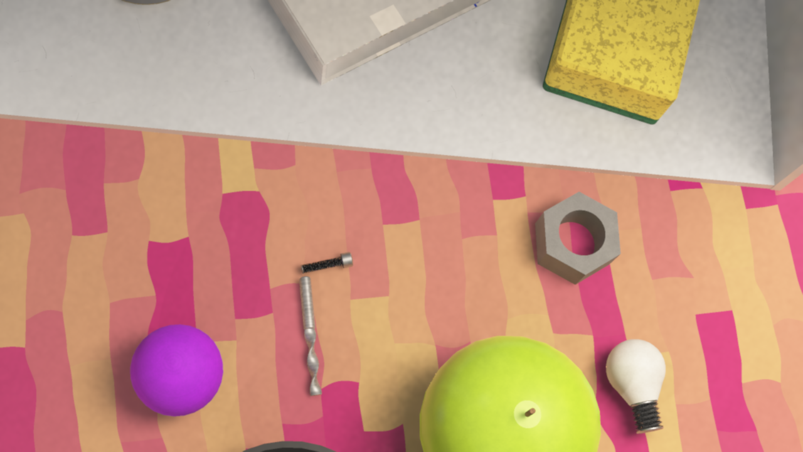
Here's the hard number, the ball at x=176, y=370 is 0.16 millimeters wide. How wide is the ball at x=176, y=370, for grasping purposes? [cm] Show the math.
0.16 millimeters can't be right, so I'll go by the picture.
Depth ≈ 51.2 cm
Edges: (135, 391), (218, 349)
Size in the image = sqrt((218 - 135)^2 + (391 - 349)^2) = 93 px
Focal length ≈ 1110 px
Actual size = depth * size in the image / focal length = 51.2 * 93 / 1110 = 4.3 cm
